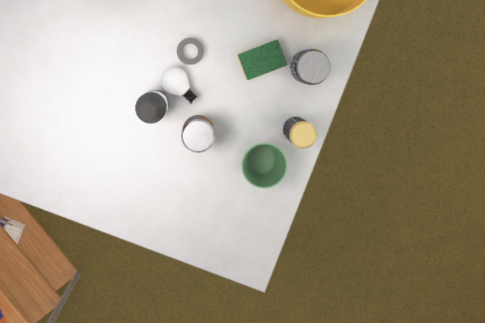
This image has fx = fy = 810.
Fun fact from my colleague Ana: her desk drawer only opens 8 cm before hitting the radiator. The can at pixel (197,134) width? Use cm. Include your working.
Distance ≈ 155.8 cm
Endpoints: (181, 134), (214, 134)
Size in pixels = 214 - 181 = 33 px
Physical size = distance · size in pixels / focal length = 155.8 · 33 / 810 = 6.3 cm
